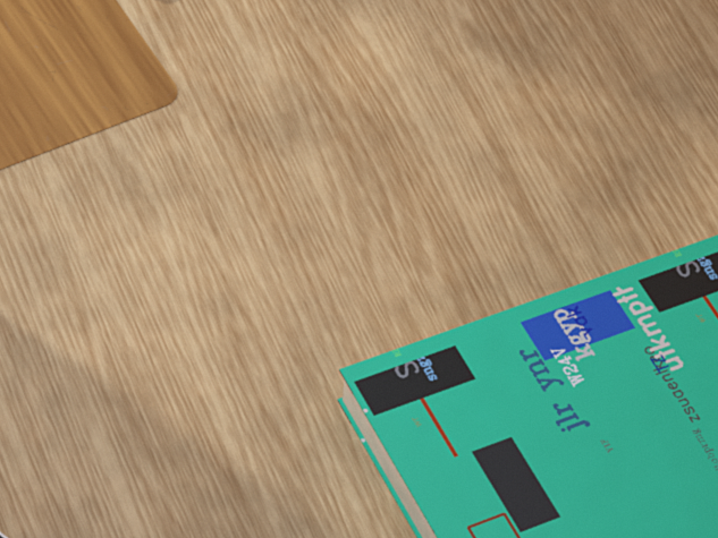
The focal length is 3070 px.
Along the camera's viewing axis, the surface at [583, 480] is 1.37 metres out.
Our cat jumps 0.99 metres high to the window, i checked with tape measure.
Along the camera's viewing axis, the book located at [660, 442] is 1.38 metres out.
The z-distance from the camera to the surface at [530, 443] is 1.38 metres.
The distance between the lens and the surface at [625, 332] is 1.42 metres.
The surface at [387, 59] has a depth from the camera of 1.55 metres.
